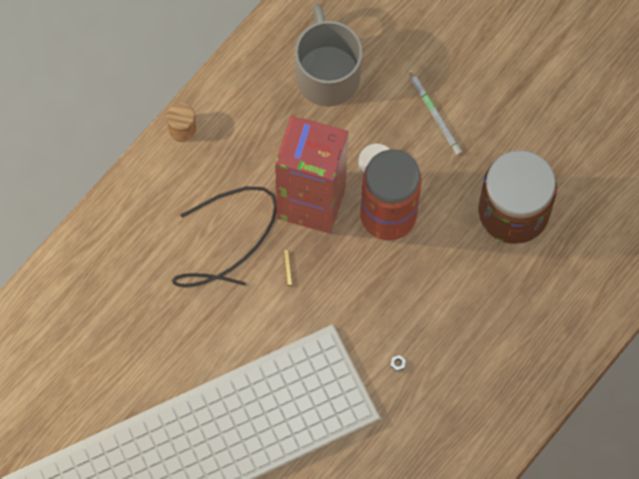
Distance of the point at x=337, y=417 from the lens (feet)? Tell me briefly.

Maybe 9.8 ft.

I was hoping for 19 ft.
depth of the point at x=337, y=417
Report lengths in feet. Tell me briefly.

It's 9.8 ft away.

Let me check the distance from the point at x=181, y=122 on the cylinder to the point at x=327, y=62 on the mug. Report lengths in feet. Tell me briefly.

Close to 0.7 ft.

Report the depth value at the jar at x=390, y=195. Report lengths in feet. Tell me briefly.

9.6 ft from the camera.

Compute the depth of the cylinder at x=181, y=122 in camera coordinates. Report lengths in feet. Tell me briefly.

10 ft from the camera.

